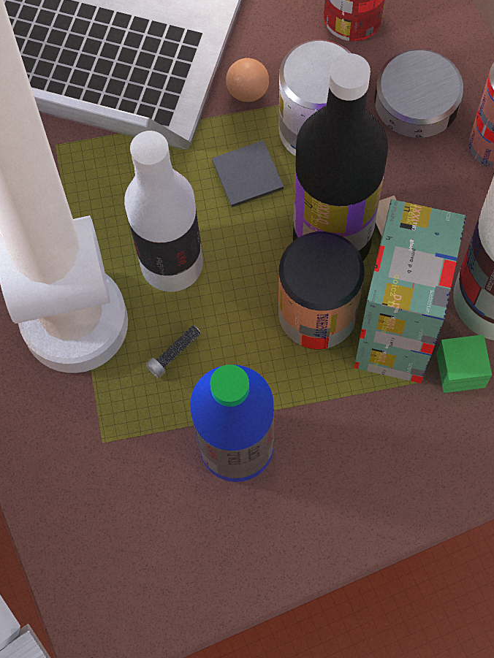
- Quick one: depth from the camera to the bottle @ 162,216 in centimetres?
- roughly 105.3 cm
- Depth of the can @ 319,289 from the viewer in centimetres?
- roughly 107.5 cm
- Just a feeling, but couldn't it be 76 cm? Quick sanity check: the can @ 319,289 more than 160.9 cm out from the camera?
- no
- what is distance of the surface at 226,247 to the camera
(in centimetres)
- roughly 121.1 cm
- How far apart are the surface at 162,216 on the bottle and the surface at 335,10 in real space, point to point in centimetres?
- roughly 33.2 cm
